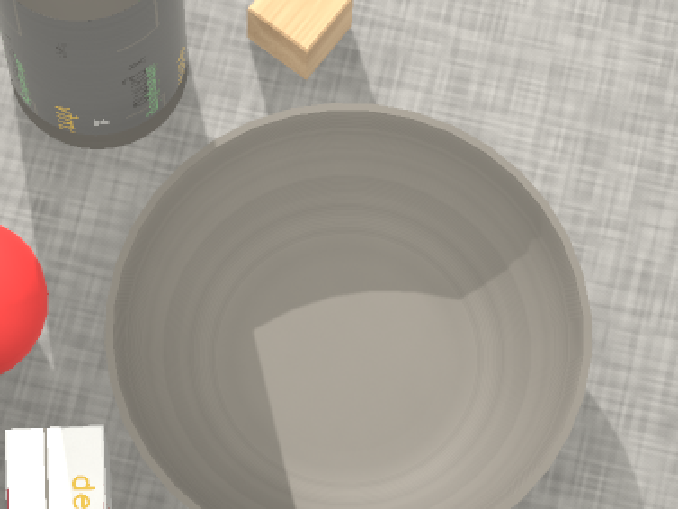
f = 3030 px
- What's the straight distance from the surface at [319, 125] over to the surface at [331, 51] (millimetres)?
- 55 mm.
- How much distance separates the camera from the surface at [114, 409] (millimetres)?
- 1127 mm.
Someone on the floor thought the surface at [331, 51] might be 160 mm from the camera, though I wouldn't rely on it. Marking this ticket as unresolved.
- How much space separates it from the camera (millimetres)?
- 1176 mm.
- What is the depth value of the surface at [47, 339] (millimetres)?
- 1136 mm.
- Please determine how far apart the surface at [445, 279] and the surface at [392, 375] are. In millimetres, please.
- 42 mm.
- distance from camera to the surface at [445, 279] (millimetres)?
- 1142 mm.
